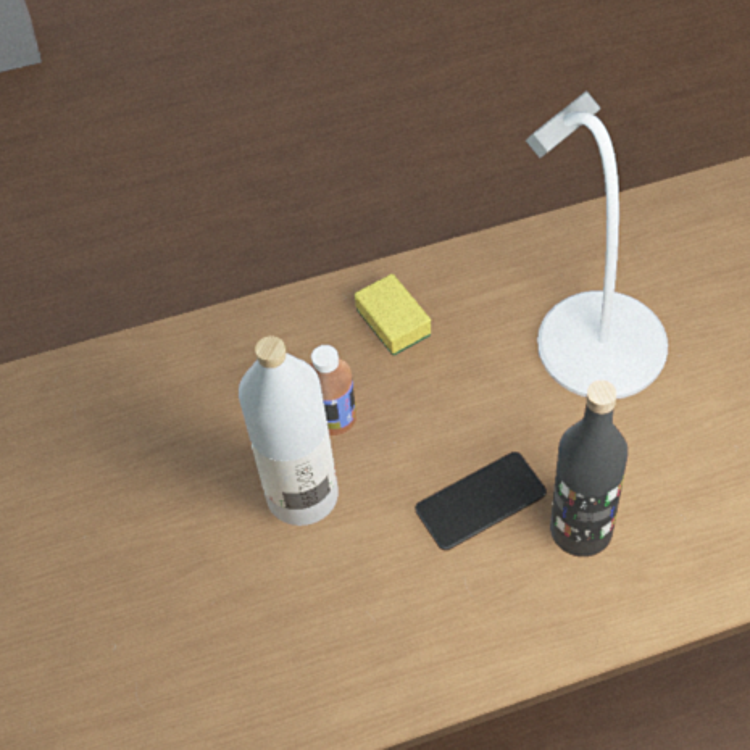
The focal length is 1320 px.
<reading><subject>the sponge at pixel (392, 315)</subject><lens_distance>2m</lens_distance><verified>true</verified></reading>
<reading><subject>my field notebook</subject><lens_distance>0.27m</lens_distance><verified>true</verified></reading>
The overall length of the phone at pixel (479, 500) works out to 0.17m.
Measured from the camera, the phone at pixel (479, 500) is 1.86m away.
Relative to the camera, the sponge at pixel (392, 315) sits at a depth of 2m.
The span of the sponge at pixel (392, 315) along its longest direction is 0.12m.
